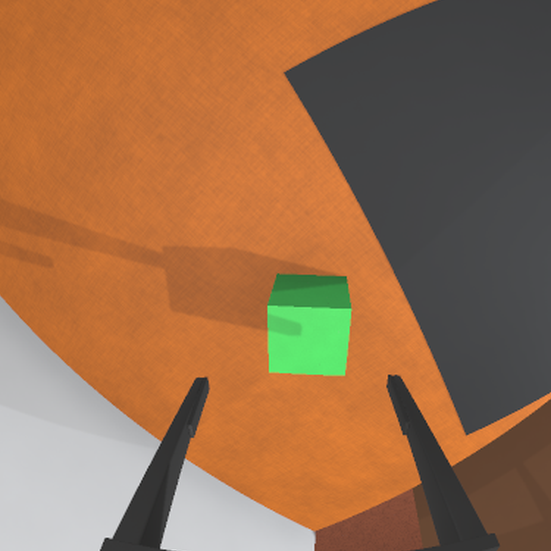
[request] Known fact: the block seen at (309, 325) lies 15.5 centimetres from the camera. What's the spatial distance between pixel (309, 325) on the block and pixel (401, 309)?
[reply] 6.1 centimetres
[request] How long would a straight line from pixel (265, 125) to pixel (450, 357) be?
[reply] 16.4 centimetres
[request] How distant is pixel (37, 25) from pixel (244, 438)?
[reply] 30.1 centimetres
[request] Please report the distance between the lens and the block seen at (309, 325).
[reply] 15.5 centimetres
